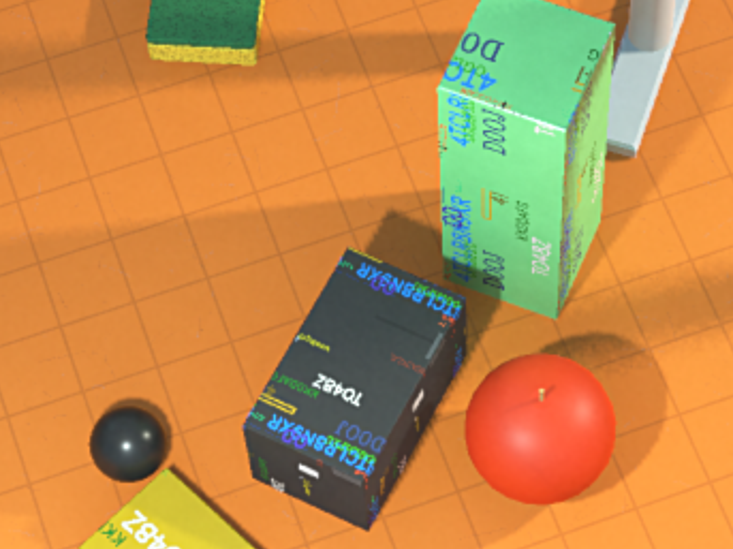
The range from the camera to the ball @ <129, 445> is 1.5m.
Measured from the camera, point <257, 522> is 1.5m away.
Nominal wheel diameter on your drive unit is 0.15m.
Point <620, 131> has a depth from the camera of 1.6m.
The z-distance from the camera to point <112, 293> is 1.5m.
